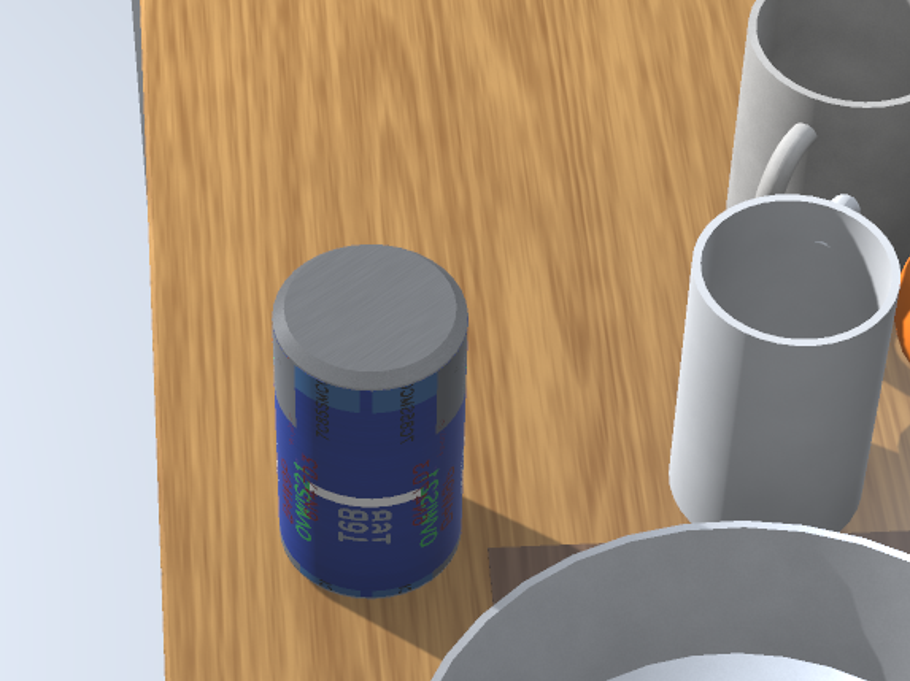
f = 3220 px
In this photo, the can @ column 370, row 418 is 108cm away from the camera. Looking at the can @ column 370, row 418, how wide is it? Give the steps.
Distance ≈ 108.0 cm (as stated)
Opposite edges: (277, 421), (464, 421)
Span in pixels = 464 - 277 = 187 px
Actual span = distance · span in pixels / focal length = 108.0 · 187 / 3220 = 6.3 cm
